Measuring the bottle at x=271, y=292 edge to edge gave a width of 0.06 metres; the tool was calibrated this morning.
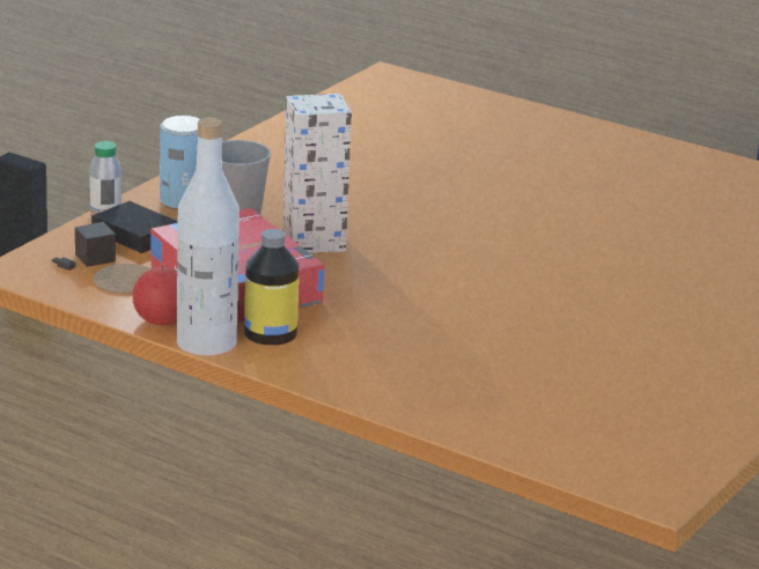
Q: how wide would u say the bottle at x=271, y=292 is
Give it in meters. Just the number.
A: 0.06
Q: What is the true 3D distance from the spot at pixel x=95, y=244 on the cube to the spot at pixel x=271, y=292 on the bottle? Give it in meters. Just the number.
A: 0.3
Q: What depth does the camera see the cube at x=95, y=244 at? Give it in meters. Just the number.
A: 2.92
